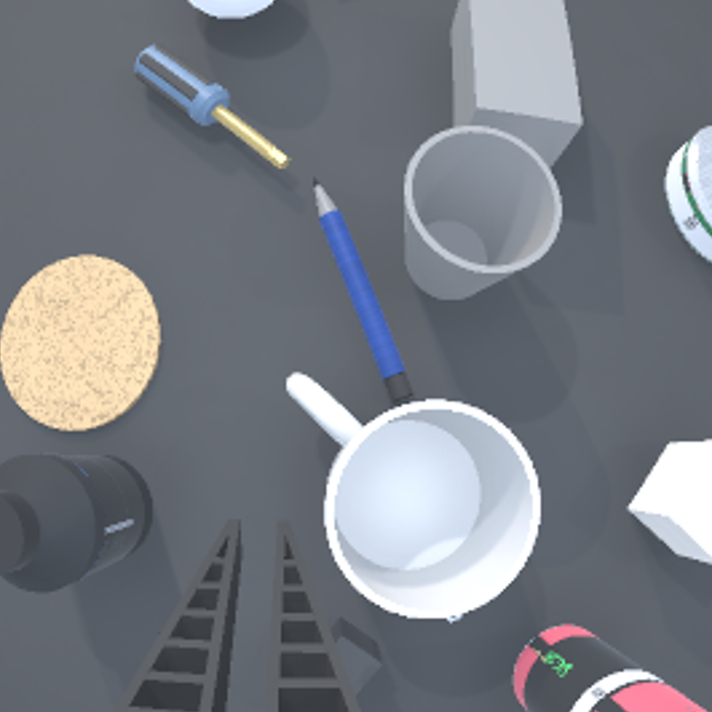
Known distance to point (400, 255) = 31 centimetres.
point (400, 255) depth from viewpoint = 31 centimetres
